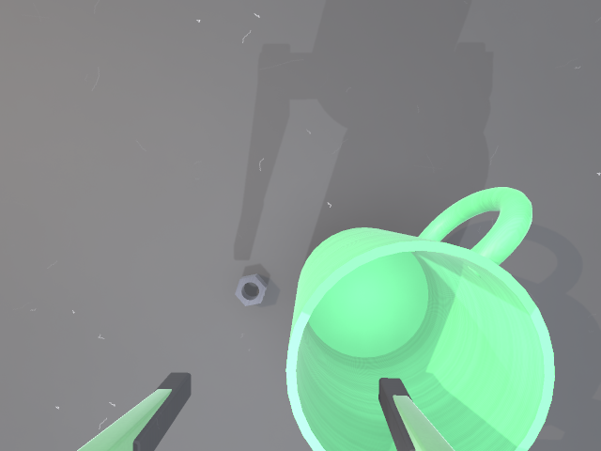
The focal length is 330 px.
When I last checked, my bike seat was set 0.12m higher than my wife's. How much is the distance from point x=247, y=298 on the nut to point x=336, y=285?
0.053m.
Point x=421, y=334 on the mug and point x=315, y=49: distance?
0.176m.
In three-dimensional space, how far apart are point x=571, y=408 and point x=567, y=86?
0.19m.
